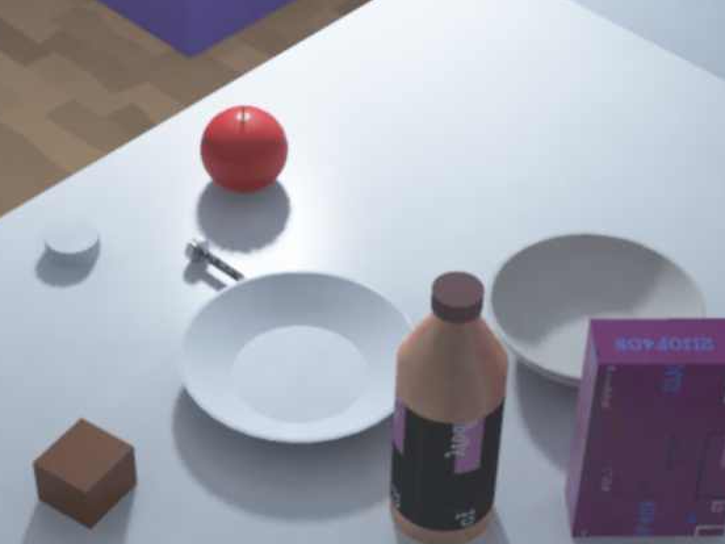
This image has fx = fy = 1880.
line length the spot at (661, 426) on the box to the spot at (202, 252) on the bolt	39 cm
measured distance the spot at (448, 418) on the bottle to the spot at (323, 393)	18 cm
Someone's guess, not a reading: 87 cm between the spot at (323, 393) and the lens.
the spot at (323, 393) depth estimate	126 cm
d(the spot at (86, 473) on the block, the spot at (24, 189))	129 cm
